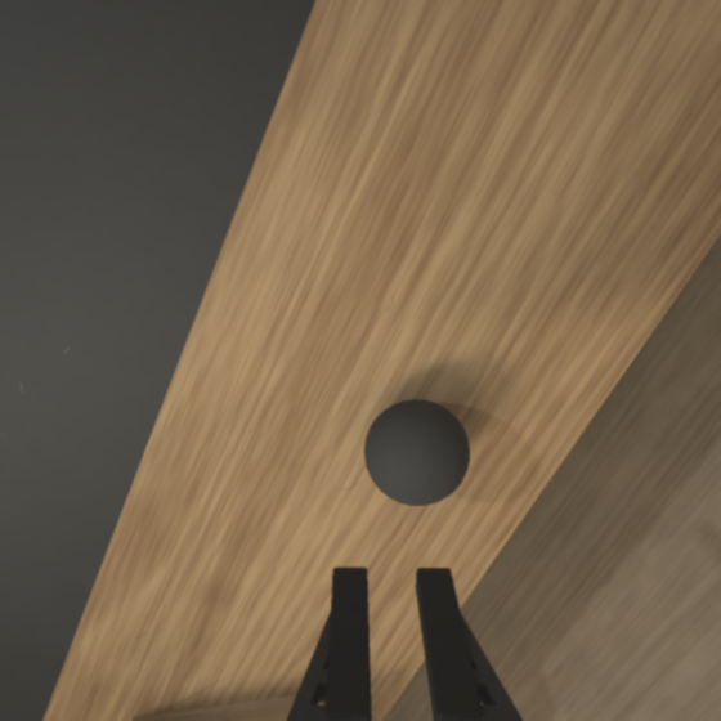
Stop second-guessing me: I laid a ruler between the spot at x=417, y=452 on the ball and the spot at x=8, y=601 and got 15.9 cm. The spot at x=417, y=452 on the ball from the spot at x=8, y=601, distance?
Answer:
15.9 cm
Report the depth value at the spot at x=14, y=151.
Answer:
Depth: 14 cm.
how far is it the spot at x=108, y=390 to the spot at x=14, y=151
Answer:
I get 6.9 cm.
